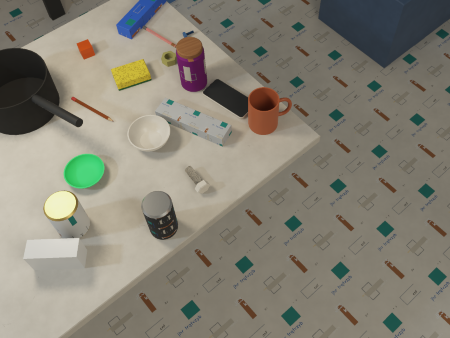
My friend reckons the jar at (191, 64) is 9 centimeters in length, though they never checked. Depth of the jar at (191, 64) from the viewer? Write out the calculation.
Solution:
True size ~ 15.1 cm
Edge pixels: (187, 36), (195, 91)
Size in the image = sqrt((195 - 187)**2 + (91 - 36)**2) = 56 px
Focal length ~ 530 px
Depth = focal length * true size / size in the image = 530 * 15.1 / 56 = 142.9 cm
